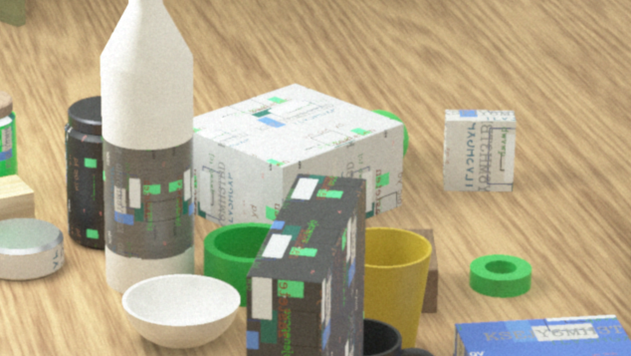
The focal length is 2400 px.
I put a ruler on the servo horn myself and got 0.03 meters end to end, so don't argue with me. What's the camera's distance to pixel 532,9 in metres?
3.17
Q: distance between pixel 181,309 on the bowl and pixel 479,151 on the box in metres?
0.44
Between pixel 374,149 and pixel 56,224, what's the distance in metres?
0.34
